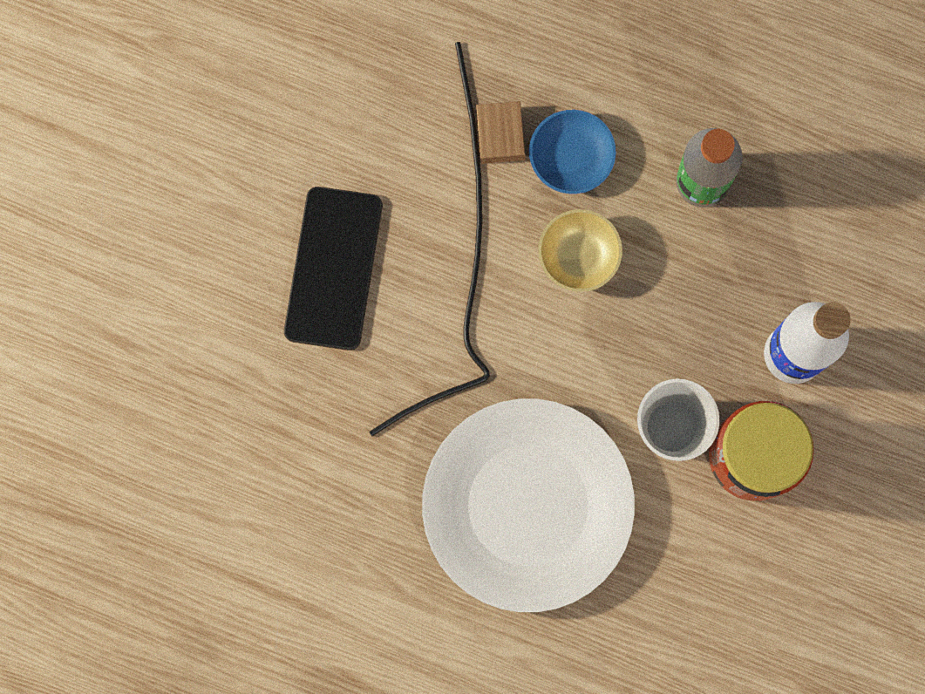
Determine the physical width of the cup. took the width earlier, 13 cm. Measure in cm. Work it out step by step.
Real size ≈ 13.0 cm (your figure)
There's nothing to calculate: the width is 13.0 cm.
